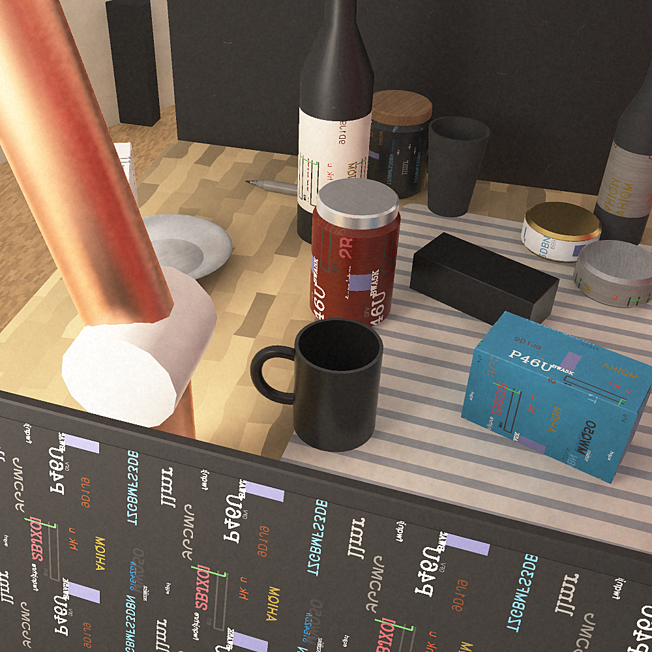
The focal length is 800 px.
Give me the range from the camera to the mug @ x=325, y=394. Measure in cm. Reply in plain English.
The camera sees the mug @ x=325, y=394 at a depth of 61 cm.
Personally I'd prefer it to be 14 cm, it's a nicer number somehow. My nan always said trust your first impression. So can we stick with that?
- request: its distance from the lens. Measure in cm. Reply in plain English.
The mug @ x=325, y=394 has a depth from the camera of 61 cm.
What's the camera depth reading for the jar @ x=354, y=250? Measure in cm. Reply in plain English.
Along the camera's viewing axis, the jar @ x=354, y=250 is 71.4 cm out.
